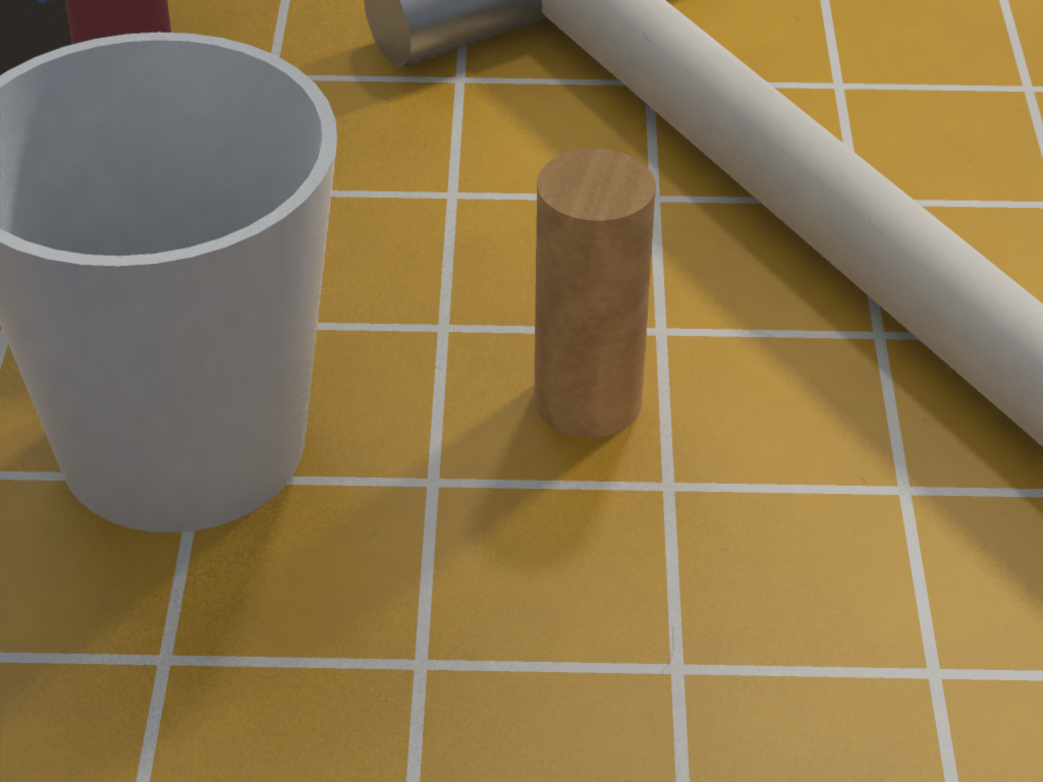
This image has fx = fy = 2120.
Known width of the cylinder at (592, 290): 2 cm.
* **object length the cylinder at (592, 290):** 5.5 cm
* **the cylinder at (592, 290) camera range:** 37.1 cm
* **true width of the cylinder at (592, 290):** 2 cm
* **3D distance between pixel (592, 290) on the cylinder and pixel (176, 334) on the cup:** 7.6 cm
